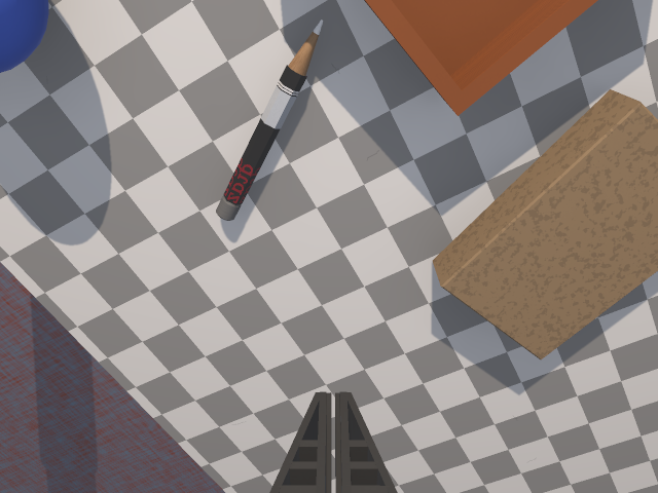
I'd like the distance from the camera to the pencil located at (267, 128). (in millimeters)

Depth: 216 millimetres.

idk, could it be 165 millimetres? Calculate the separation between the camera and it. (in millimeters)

I'd estimate 216 millimetres.

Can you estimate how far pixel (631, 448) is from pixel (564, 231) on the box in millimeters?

The distance is about 190 millimetres.

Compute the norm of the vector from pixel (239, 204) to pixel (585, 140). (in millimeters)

Roughly 153 millimetres in a straight line.

